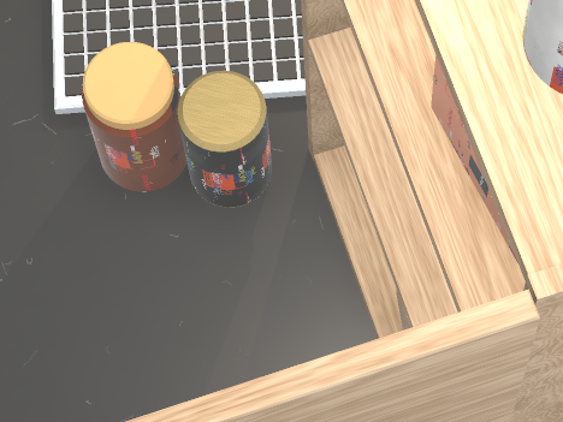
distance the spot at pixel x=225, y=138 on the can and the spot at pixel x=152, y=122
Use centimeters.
about 5.6 centimeters
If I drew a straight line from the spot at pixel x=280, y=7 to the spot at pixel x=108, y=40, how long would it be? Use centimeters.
about 14.3 centimeters
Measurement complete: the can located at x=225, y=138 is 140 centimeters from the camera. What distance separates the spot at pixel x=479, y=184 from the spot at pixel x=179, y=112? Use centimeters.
about 41.1 centimeters
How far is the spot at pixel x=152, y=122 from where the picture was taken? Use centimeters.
about 140.4 centimeters
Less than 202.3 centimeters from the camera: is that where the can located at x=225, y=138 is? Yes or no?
yes
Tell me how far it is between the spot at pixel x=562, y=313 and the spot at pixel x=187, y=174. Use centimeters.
about 69.9 centimeters
